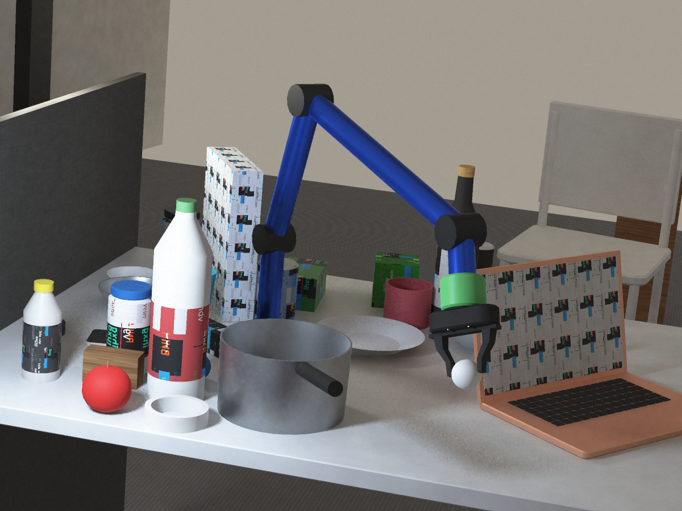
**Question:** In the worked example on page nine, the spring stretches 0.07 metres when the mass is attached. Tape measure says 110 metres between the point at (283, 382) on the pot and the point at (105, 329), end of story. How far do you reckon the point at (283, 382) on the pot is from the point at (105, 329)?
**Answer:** It looks closer to 0.53 metres, so I'd double-check that 110 metres.

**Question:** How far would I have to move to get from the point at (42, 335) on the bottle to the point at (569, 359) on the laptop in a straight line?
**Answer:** Roughly 0.86 metres.

